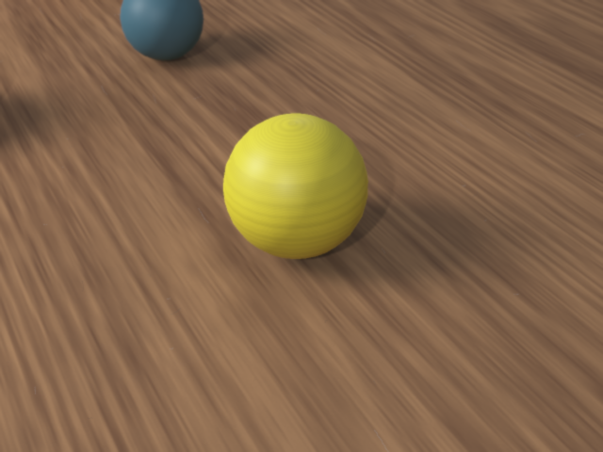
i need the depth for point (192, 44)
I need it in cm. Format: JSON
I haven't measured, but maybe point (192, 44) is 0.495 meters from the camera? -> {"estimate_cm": 54.4}
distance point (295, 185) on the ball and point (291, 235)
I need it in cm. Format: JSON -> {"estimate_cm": 2.3}
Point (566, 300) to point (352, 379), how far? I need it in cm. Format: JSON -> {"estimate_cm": 10.4}
